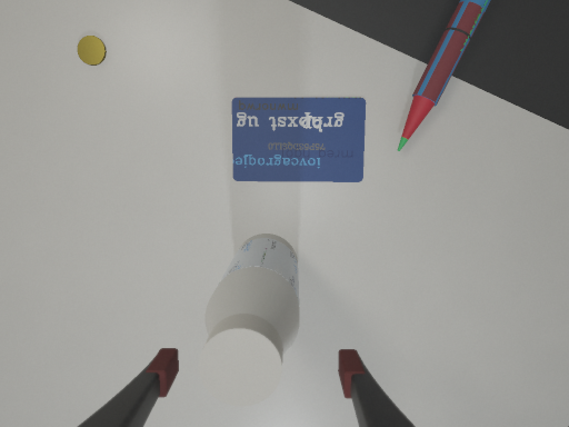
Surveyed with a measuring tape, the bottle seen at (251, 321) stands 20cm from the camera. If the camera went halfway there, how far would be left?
That comes to 10cm.
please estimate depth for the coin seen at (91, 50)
The distance between the lens and the coin seen at (91, 50) is 35cm.
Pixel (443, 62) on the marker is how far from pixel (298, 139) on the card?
The straight-line distance between pixel (298, 139) on the card and pixel (443, 62) on the marker is 13cm.
